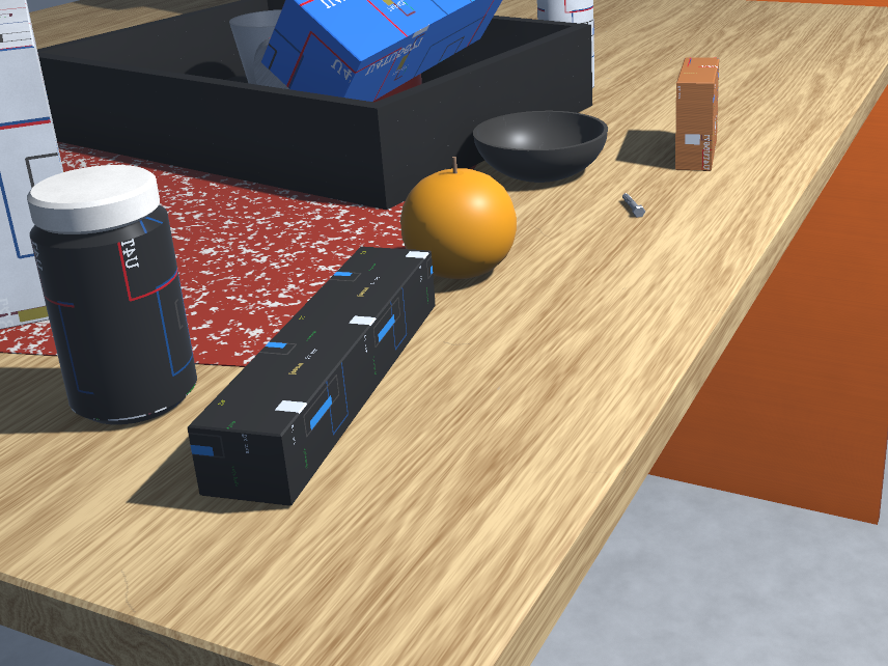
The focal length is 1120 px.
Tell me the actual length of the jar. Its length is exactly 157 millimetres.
157 millimetres
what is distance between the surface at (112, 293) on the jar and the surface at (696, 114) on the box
595 millimetres
